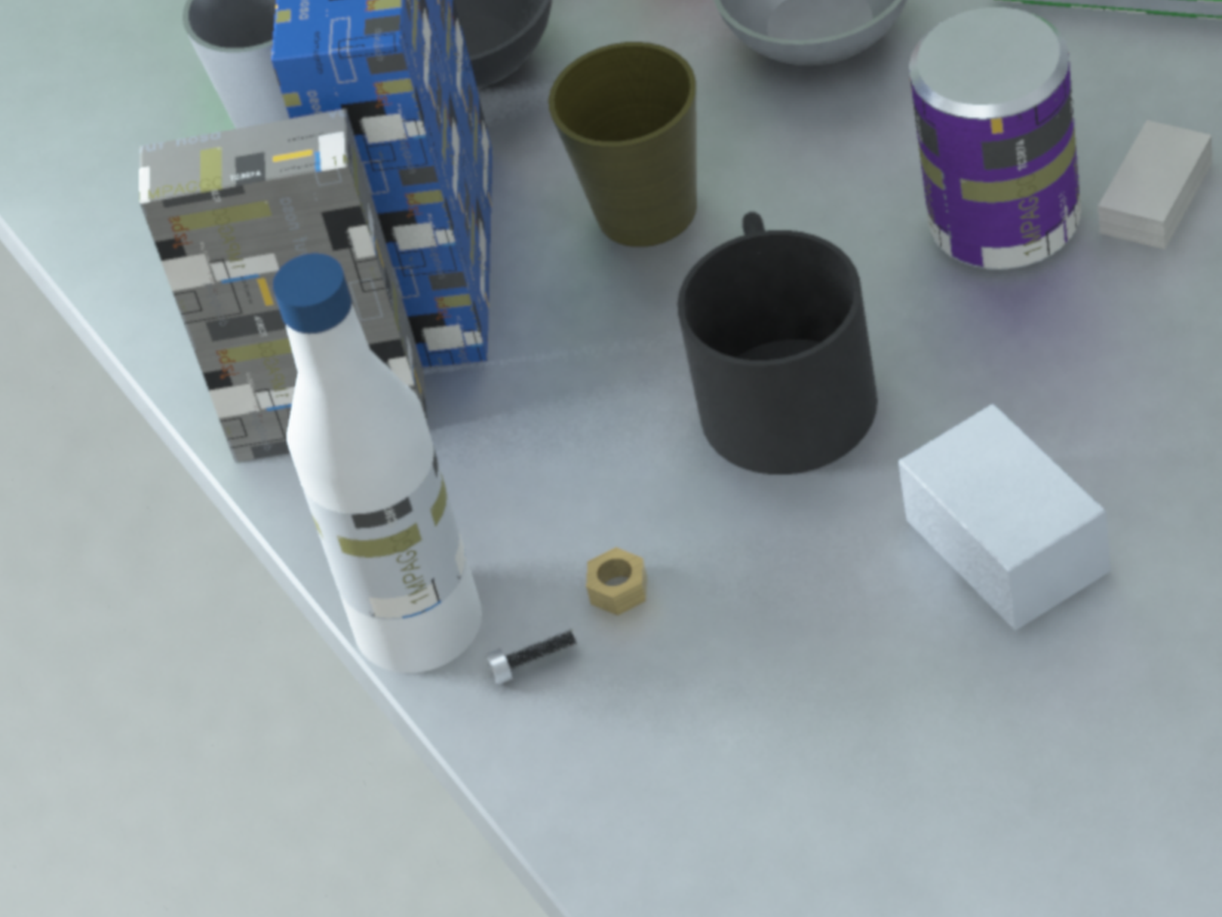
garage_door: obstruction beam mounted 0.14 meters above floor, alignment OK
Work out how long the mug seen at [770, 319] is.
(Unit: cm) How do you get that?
Distance ≈ 162.0 cm
Edge pixels: (756, 213), (795, 472)
Apparent span = sqrt((795 - 756)^2 + (472 - 213)^2) = 262 px
Focal length ≈ 3470 px
Physical span = distance * apparent span / focal length = 162.0 * 262 / 3470 = 12.2 cm
